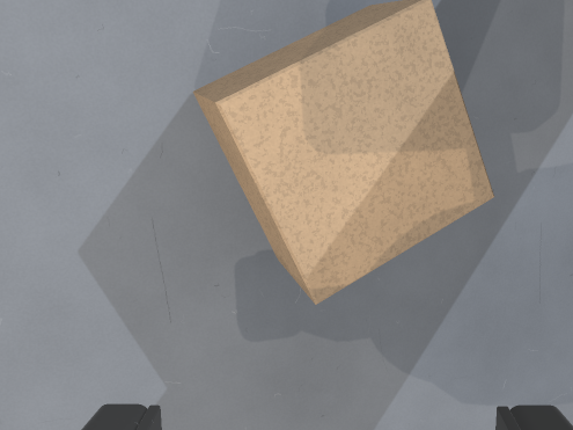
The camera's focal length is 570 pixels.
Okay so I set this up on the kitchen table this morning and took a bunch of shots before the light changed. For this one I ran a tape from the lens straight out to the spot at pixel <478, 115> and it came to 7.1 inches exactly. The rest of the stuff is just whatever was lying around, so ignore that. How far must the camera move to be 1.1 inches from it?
6 inches
